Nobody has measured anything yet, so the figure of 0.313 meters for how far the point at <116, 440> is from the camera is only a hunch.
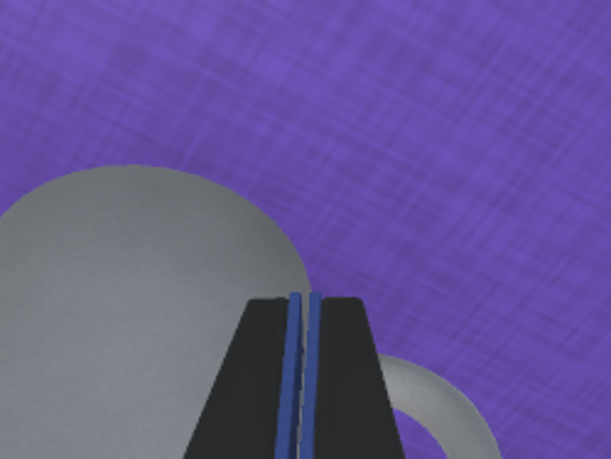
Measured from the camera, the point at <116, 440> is 0.156 meters away.
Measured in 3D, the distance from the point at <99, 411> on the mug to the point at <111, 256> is 0.037 meters.
